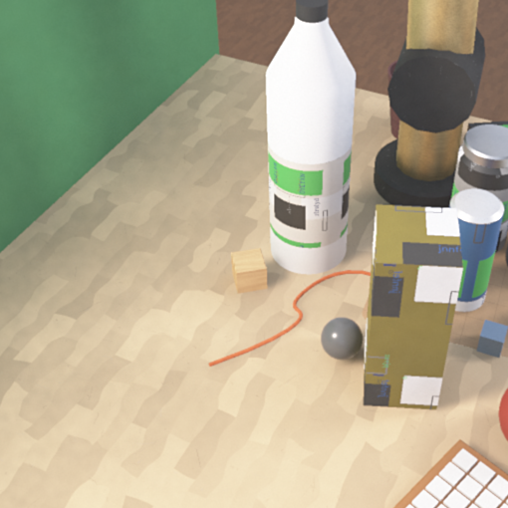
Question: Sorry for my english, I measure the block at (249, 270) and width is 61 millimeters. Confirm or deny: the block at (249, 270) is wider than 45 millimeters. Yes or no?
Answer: Yes.

